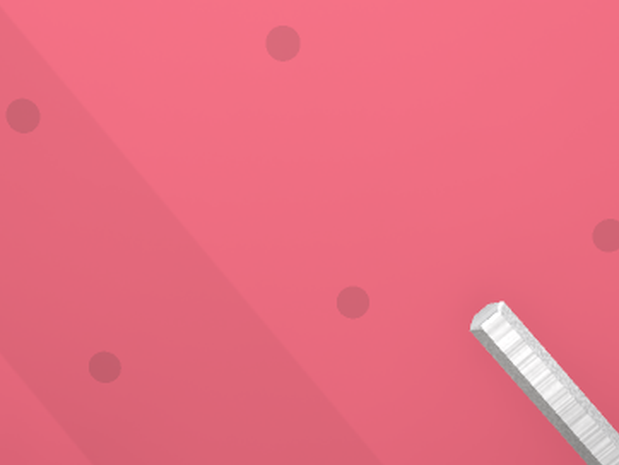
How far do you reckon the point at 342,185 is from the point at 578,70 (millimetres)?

About 54mm, straight-line.

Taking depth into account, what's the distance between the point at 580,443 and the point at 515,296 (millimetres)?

Estimated: 34mm.

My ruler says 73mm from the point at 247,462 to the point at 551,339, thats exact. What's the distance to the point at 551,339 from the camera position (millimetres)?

140mm.

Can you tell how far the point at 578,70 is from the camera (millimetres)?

132mm from the camera.

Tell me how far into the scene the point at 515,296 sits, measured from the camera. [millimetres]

The depth is 139mm.

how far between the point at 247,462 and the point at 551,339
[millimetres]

I get 73mm.

